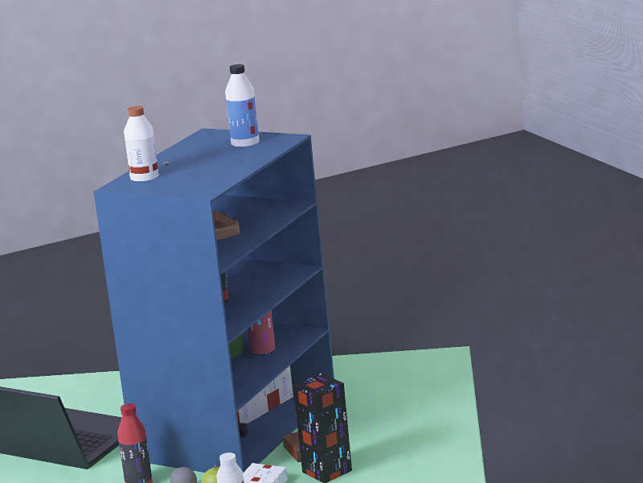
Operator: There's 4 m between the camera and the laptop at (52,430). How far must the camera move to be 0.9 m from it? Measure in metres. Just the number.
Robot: 3.1
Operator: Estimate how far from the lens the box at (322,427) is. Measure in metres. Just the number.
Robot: 3.83
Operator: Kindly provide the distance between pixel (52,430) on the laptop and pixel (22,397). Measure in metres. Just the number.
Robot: 0.11
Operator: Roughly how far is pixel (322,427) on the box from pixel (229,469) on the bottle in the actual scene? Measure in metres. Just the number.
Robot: 0.24
